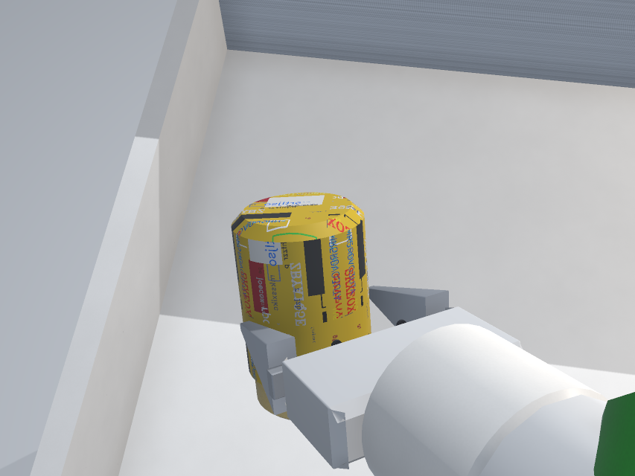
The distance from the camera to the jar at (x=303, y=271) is 34.7 cm.
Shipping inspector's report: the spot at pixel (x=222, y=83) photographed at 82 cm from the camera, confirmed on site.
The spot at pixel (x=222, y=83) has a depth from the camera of 82 cm.
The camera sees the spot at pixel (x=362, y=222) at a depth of 38.5 cm.
